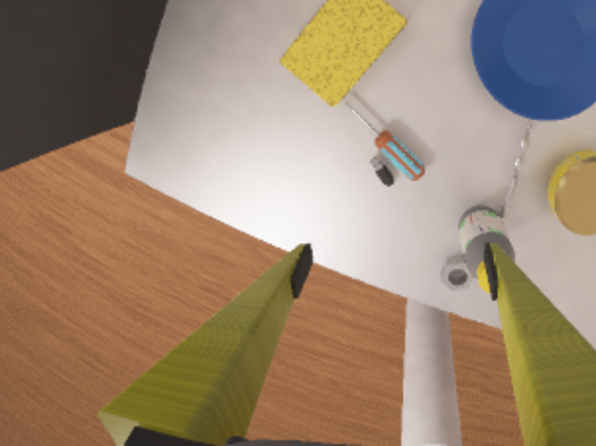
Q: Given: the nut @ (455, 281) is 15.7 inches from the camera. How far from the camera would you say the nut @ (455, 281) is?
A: 15.7 inches.
